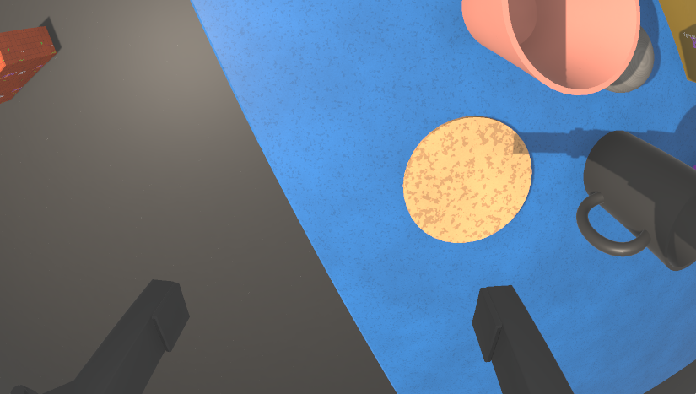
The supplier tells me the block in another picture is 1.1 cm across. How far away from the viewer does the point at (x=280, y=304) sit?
~144.8 cm

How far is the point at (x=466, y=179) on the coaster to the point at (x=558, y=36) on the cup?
~12.3 cm

